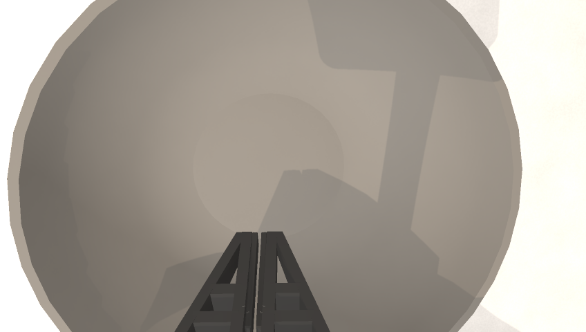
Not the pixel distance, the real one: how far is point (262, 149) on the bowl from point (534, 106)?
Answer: 122 mm
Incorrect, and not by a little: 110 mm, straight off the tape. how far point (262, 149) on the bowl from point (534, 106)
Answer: 110 mm
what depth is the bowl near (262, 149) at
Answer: 166 mm
